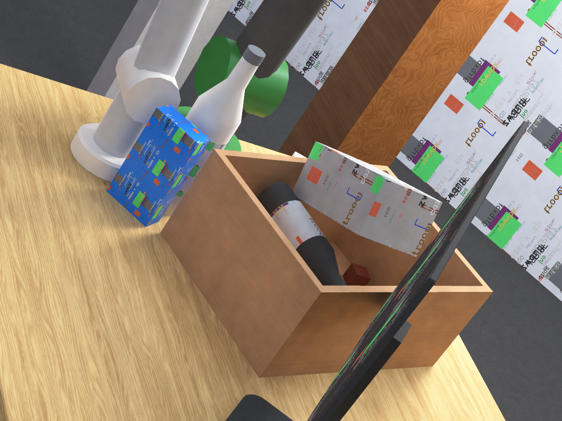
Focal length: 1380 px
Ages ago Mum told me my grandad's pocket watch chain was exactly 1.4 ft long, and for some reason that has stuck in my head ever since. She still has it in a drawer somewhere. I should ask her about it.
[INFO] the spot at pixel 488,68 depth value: 15.8 ft
